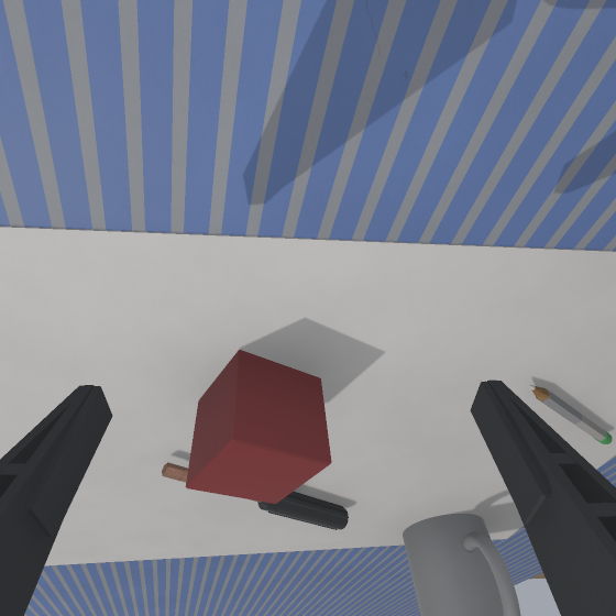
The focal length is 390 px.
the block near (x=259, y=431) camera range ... 14 cm
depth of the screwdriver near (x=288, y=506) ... 24.9 cm
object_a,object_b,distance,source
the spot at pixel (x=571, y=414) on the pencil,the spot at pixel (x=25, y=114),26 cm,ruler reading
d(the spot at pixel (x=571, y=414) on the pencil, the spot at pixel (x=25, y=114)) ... 26 cm
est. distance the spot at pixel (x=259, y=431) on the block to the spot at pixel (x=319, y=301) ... 5.2 cm
